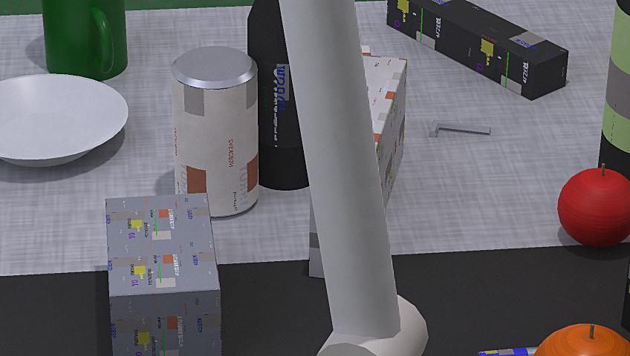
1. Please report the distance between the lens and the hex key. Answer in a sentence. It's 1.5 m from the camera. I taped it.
The depth is 1.5 m.
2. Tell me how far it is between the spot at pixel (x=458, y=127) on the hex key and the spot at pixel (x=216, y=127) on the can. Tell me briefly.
0.26 m
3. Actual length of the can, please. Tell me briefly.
0.13 m.
